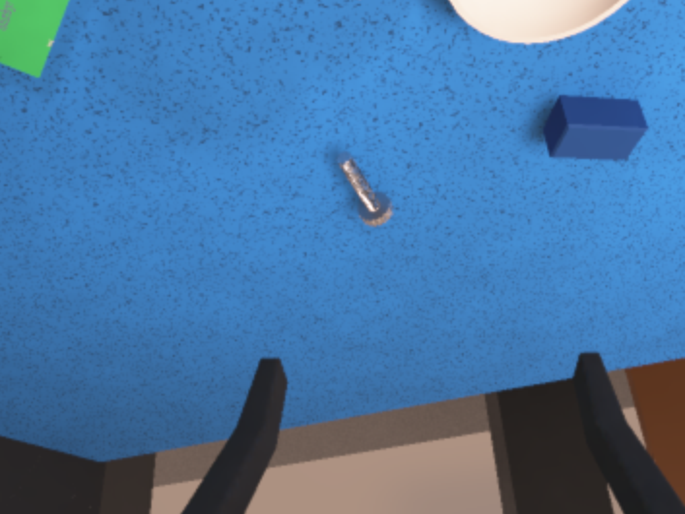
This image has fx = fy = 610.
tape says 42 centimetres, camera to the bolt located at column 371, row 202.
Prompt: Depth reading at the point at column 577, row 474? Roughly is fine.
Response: ~159 centimetres

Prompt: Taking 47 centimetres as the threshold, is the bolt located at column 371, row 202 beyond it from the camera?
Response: no

